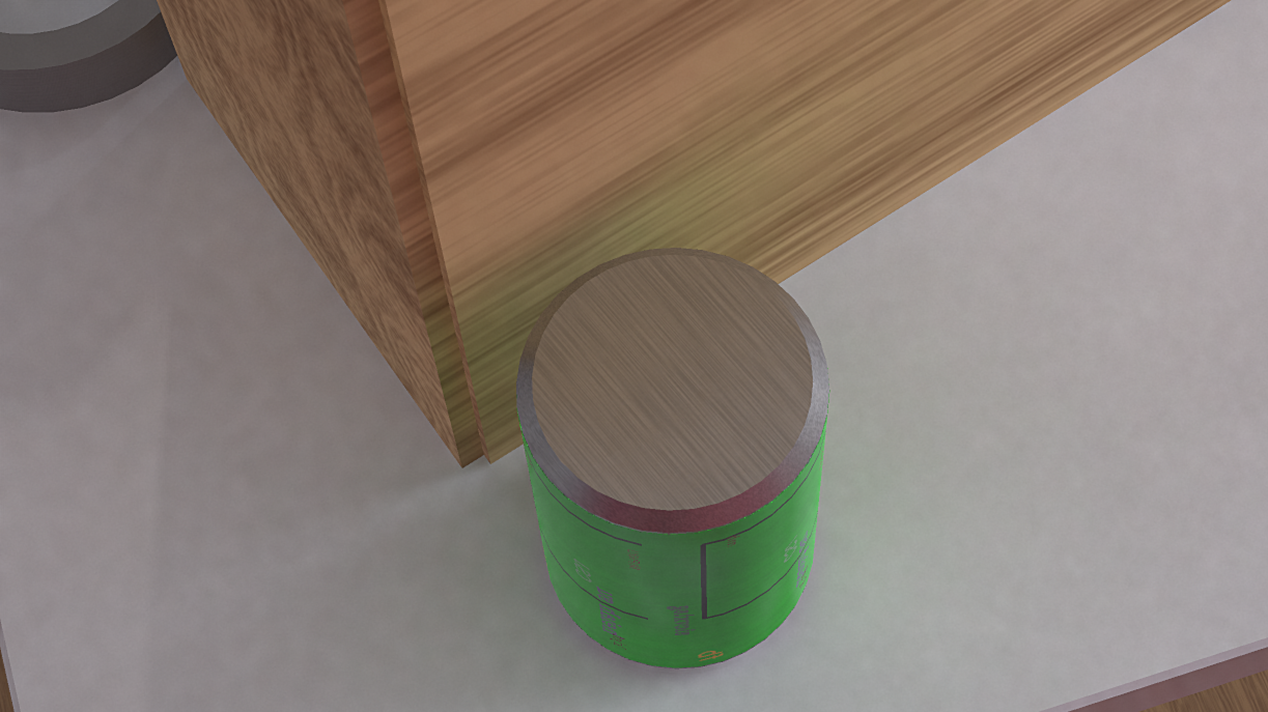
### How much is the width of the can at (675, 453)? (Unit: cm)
6.9

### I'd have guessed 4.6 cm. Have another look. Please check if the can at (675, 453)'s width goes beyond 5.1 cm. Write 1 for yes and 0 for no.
1

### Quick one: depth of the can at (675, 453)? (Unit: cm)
55.9

